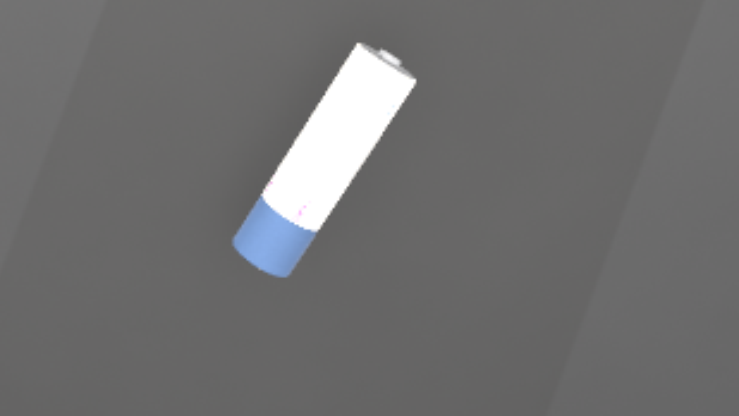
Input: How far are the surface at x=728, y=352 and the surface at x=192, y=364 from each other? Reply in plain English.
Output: approx 0.13 metres
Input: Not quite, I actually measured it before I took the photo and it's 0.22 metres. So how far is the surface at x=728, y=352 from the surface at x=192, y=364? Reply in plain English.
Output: From what you told me, 0.22 metres.
